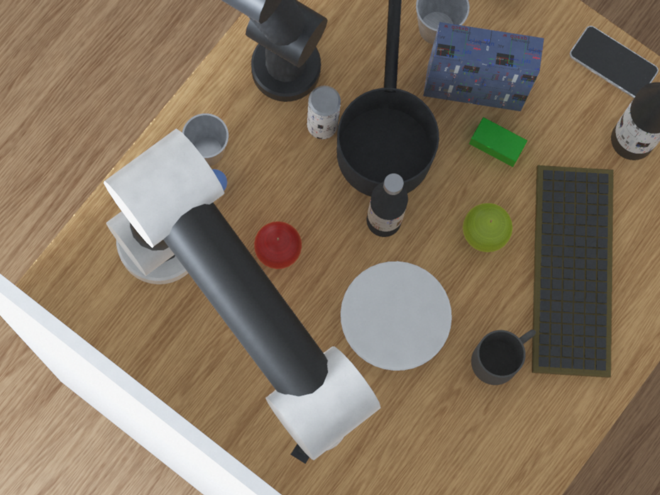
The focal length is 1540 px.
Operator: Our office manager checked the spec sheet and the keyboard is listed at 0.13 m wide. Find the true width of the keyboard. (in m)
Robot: 0.13 m
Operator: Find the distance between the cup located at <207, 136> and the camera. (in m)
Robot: around 2.68 m
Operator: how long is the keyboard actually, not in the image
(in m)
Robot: around 0.36 m
